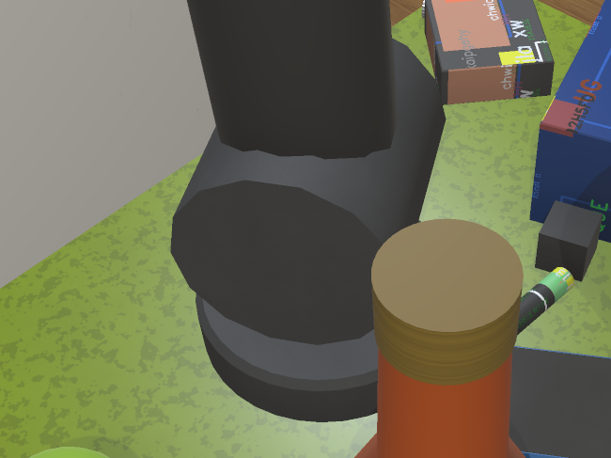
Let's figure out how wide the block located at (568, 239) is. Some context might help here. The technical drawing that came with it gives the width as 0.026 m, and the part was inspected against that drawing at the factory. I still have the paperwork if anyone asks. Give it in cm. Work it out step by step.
Actual size: about 2.6 cm (from the question)
No estimate is needed, so the answer is 2.6 cm.
